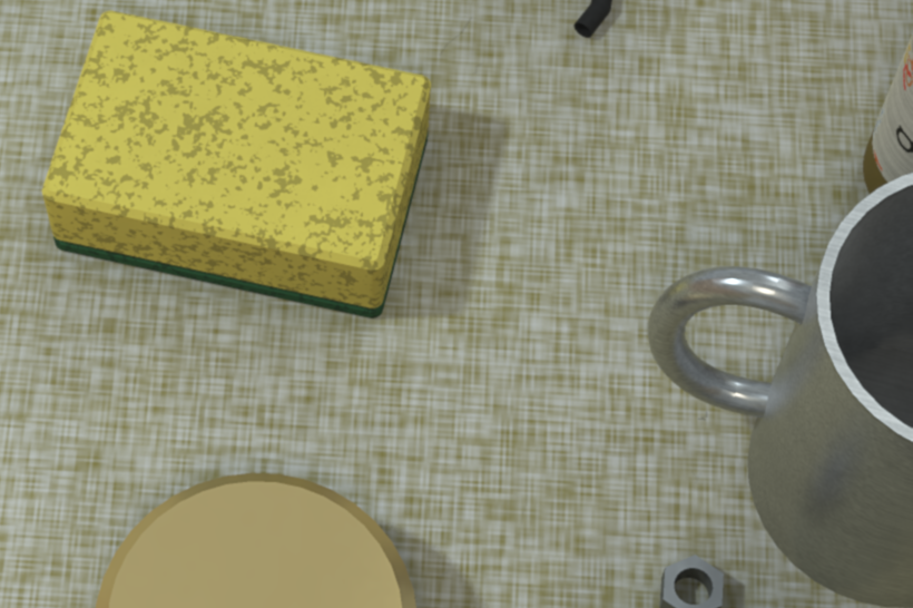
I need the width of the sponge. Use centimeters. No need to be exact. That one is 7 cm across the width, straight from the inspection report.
7 cm

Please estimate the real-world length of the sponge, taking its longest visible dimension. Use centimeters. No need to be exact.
Approx. 10 cm

